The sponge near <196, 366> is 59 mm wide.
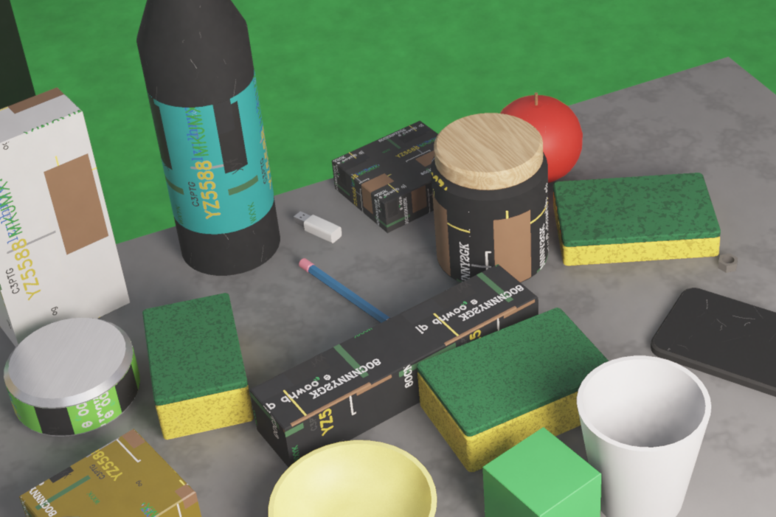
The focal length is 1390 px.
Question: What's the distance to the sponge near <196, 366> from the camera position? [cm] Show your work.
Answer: Physical span ≈ 5.9 cm (as stated)
Edge pixels: (151, 375), (241, 356)
Apparent span = √((241 - 151)² + (375 - 356)²) = 92 px
Distance from the camera = focal length × physical span / apparent span = 1390 × 5.9 / 92 = 89.1 cm
